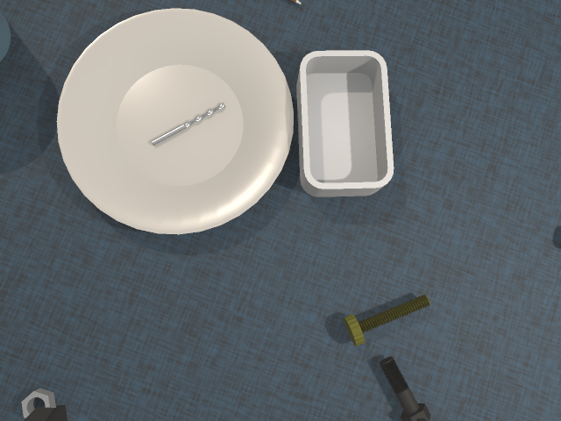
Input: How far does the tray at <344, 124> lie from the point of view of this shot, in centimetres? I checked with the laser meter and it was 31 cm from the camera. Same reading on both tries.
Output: 31
